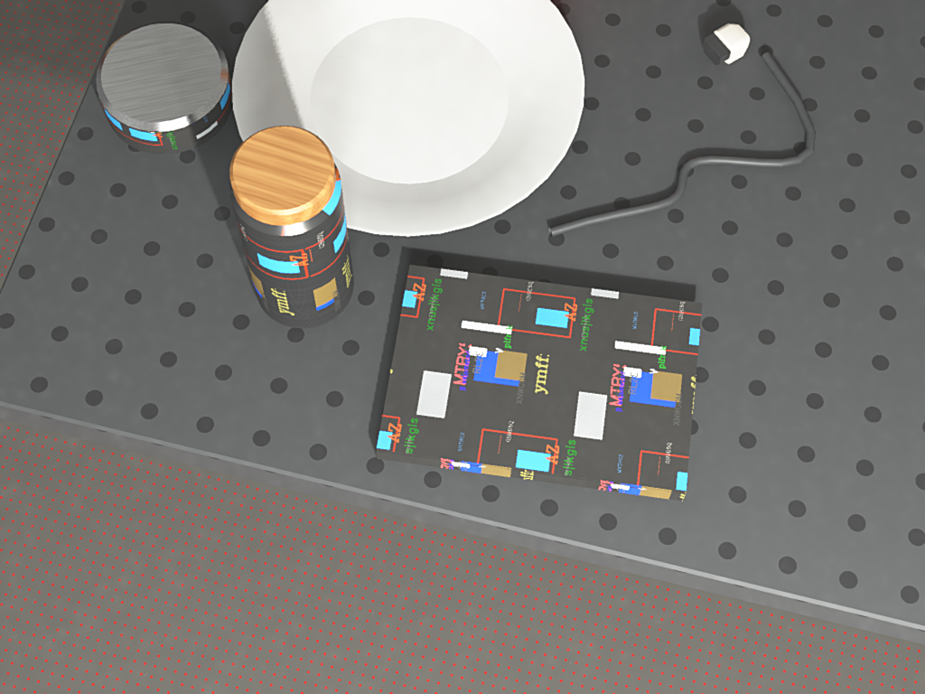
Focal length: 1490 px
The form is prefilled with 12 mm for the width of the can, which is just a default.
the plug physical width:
28 mm
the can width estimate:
83 mm
